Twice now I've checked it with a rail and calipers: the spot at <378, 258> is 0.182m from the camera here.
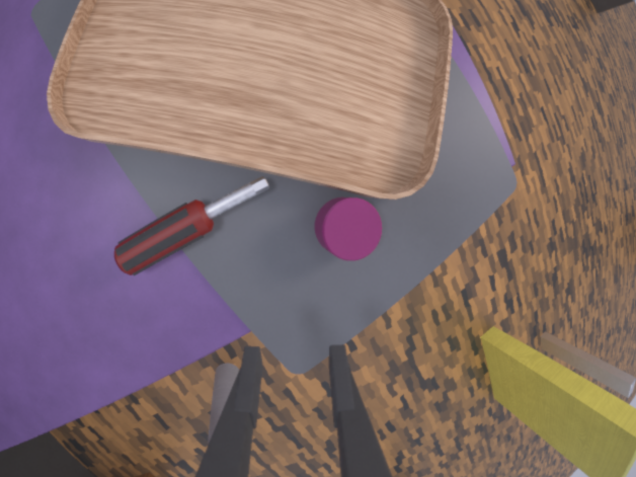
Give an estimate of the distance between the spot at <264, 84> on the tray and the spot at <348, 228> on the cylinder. I get 0.087m.
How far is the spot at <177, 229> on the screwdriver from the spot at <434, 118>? 0.152m
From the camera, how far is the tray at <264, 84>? The depth is 0.151m.
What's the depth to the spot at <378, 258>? 0.182m, as you mentioned.
